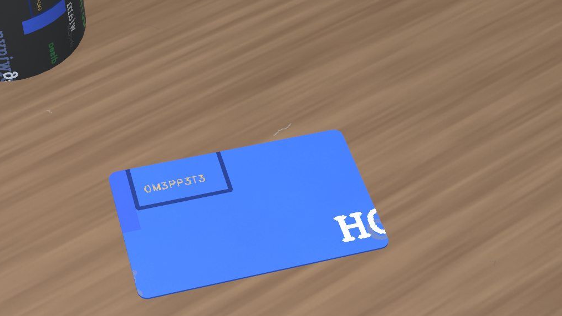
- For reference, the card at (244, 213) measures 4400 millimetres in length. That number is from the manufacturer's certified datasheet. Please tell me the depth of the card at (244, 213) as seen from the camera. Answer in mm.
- 344 millimetres
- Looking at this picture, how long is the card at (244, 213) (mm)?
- That 4400 millimetres doesn't fit this picture. I'd estimate 86 millimetres.
